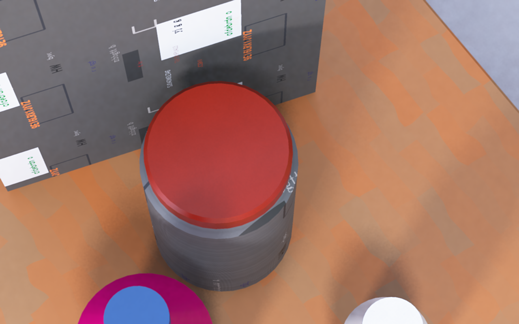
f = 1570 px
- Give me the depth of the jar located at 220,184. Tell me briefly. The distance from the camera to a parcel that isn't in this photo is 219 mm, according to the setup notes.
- 775 mm, roughly.
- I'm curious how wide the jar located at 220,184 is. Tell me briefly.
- 78 mm or so.
